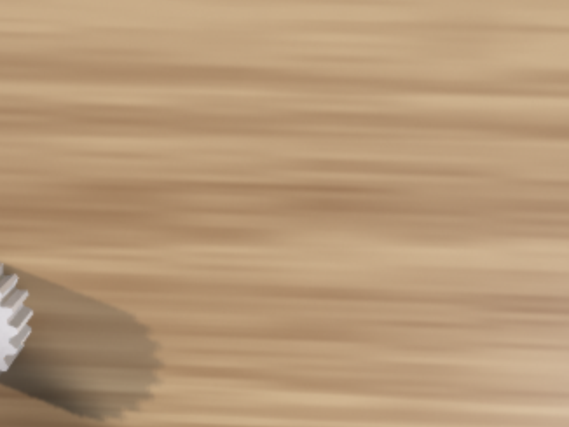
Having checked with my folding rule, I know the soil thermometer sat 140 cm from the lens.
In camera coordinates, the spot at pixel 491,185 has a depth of 15.9 cm.
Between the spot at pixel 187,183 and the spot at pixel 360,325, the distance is 4.5 cm.
